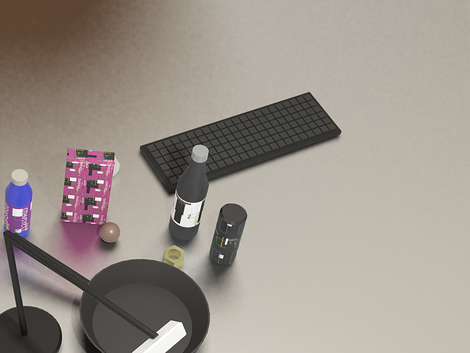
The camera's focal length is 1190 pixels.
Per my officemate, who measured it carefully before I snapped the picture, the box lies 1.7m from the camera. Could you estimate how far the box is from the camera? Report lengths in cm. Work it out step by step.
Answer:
Distance ≈ 170.0 cm (from the question)
There's nothing to calculate: the depth is 170.0 cm.
